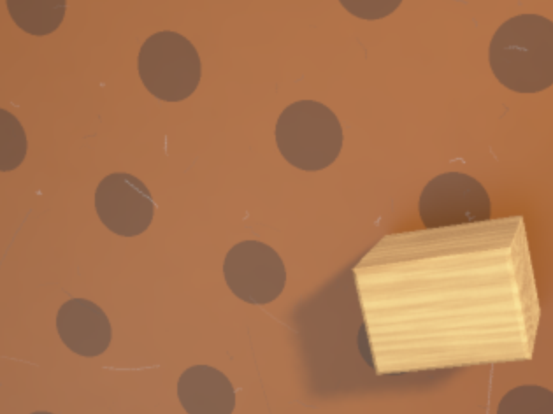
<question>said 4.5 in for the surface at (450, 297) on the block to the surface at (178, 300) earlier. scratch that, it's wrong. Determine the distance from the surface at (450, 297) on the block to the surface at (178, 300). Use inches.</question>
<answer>4.7</answer>
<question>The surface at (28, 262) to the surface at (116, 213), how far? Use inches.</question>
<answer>1.8</answer>
